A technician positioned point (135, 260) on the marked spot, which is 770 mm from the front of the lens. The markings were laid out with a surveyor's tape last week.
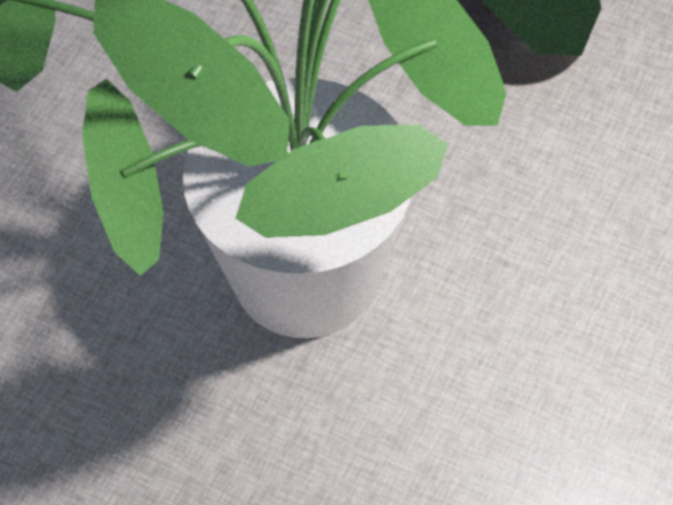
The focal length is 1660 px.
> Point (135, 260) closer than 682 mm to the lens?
no
